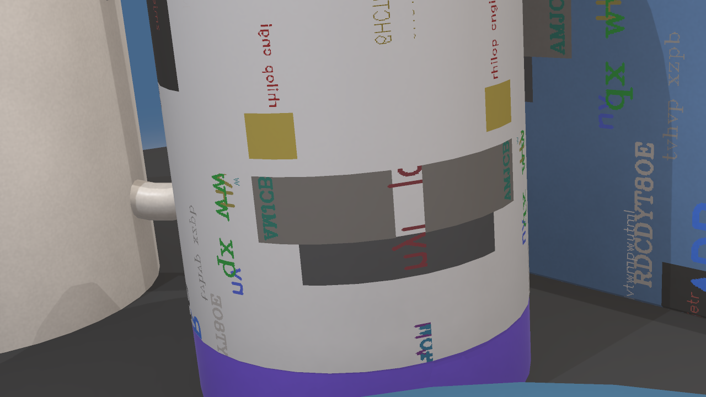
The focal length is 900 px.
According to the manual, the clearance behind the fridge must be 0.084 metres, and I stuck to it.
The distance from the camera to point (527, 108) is 0.217 metres.
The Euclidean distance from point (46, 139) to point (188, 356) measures 0.059 metres.
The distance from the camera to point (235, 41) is 0.141 metres.
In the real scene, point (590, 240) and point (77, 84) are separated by 0.126 metres, point to point.
